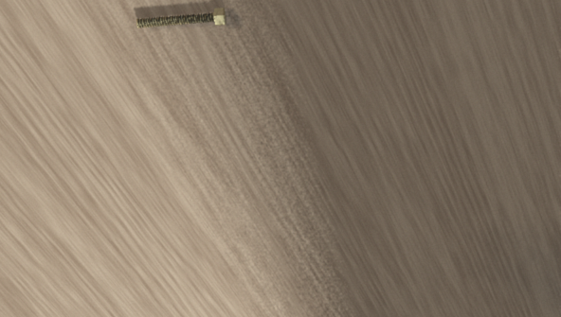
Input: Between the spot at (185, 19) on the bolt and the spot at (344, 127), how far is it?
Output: Around 6 cm, point to point.
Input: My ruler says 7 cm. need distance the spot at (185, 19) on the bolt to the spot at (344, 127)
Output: Straight line: 7 cm.
